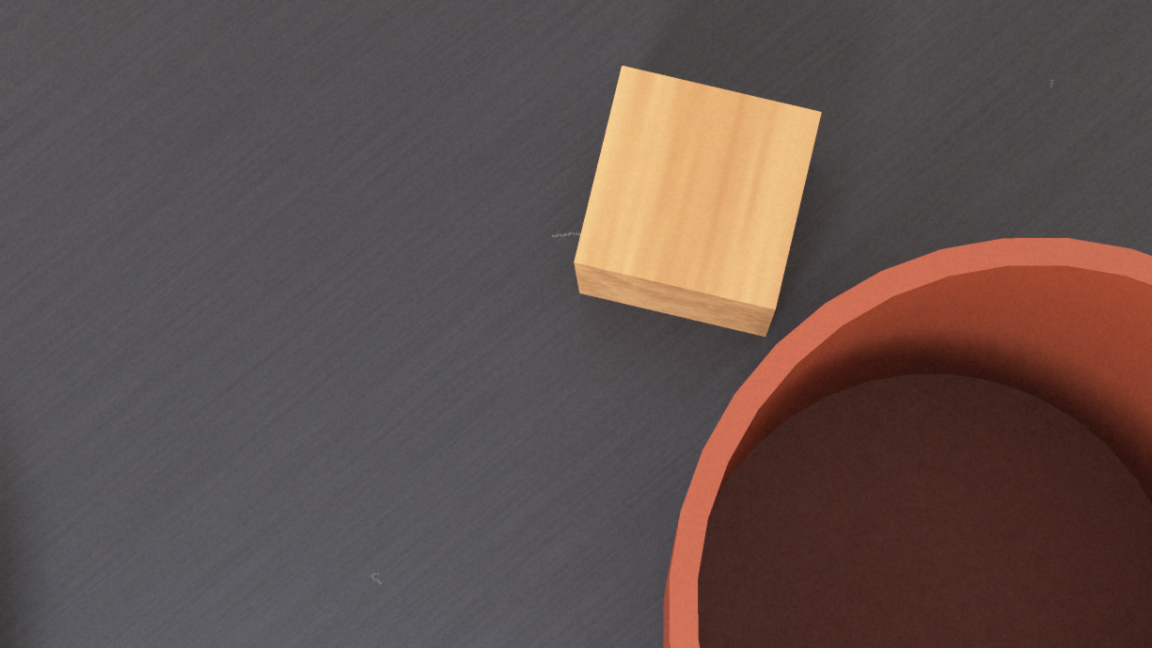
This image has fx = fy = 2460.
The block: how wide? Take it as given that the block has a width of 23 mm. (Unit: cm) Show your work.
Actual span = 2.3 cm (as stated)
No estimate is needed, so the answer is 2.3 cm.
